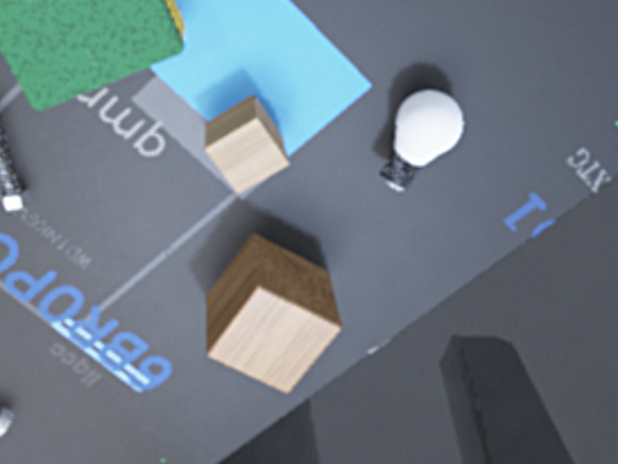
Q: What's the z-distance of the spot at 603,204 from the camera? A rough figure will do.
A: Approximately 138 cm.
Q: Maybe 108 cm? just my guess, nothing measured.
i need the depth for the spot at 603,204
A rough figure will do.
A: That's 138 cm.
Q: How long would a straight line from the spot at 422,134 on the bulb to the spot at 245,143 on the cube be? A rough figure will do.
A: Straight line: 6 cm.
